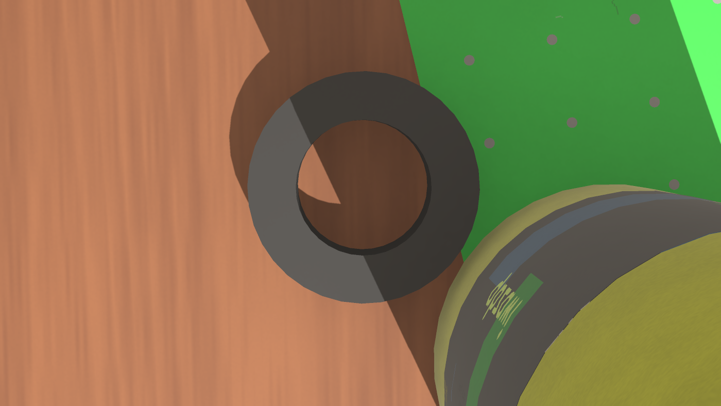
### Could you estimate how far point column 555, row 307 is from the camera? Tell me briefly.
Maybe 25.1 cm.

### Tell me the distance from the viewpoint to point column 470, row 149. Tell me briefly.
About 37 cm.

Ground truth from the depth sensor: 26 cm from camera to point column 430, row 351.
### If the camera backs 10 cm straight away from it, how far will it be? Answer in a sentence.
That would be 36 cm.

